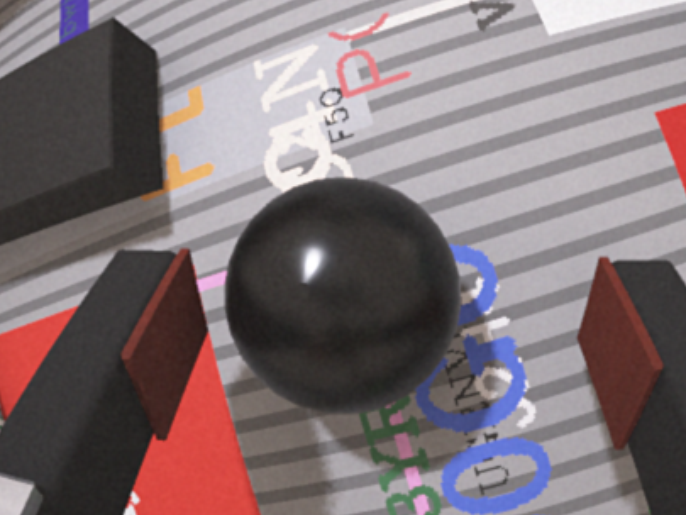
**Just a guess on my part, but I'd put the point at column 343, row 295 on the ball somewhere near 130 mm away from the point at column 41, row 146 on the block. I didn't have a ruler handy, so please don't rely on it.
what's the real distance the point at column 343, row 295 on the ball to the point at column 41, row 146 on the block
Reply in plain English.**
~95 mm

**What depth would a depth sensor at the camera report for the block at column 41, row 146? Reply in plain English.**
Roughly 123 mm from the viewpoint.

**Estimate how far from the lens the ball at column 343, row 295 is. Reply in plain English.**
Approximately 77 mm.

